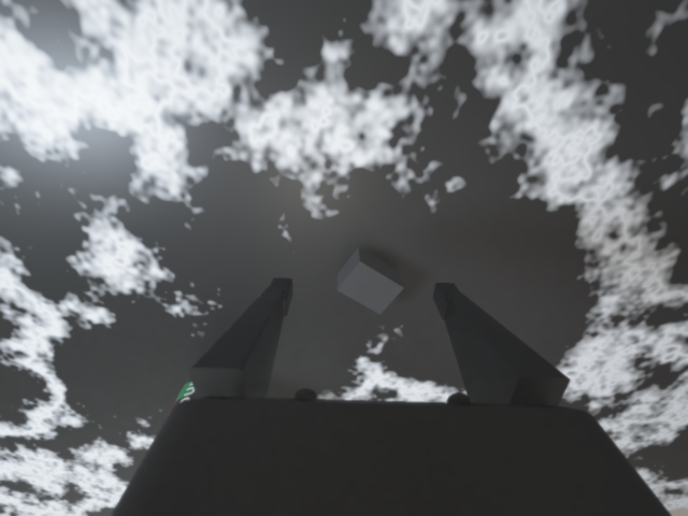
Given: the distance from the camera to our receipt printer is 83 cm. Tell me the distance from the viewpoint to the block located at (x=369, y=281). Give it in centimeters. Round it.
20
